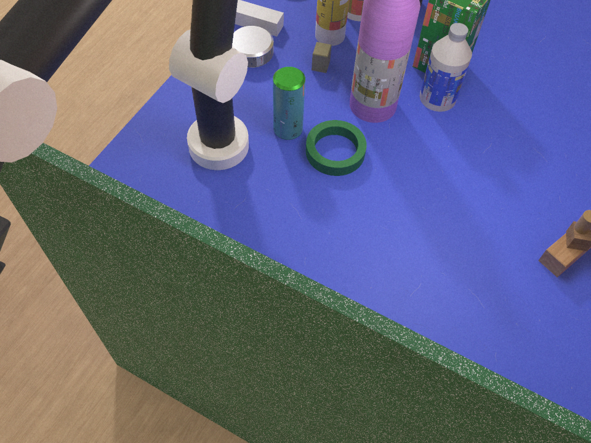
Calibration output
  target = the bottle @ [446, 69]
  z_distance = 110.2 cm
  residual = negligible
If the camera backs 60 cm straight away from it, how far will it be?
170.2 cm
